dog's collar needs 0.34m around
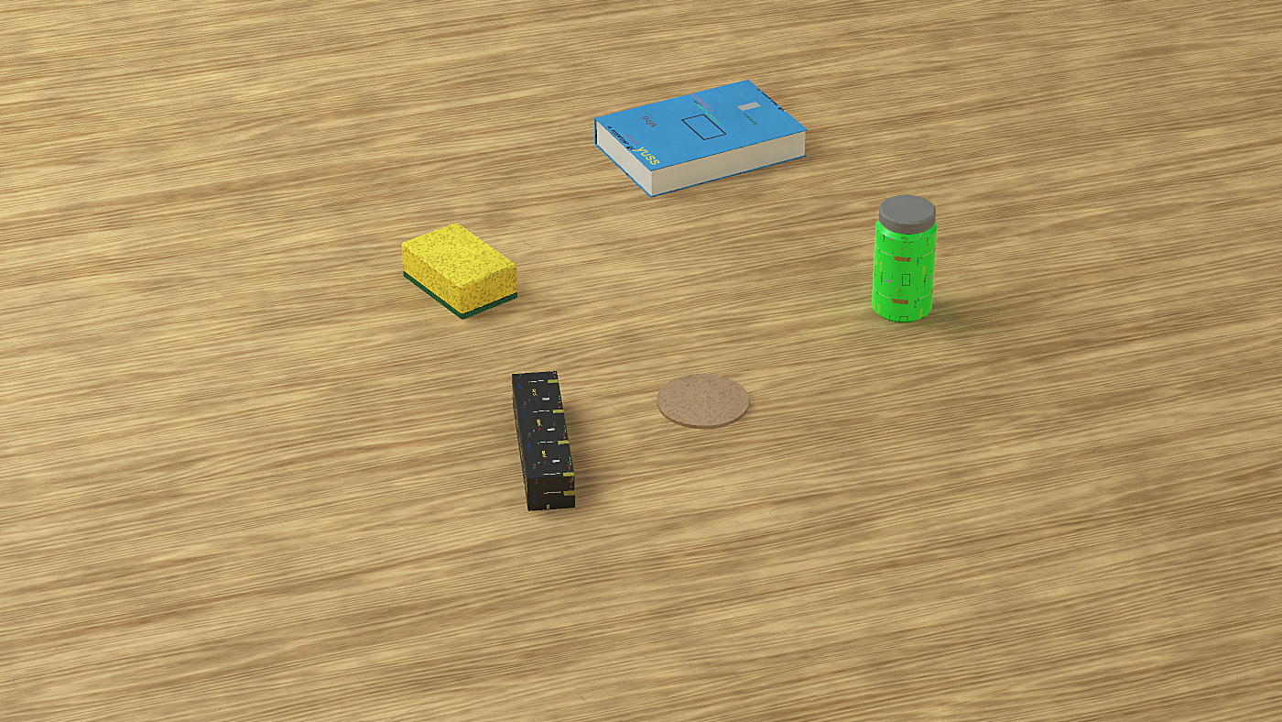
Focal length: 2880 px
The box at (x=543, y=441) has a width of 0.05m.
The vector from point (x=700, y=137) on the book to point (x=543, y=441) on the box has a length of 0.61m.
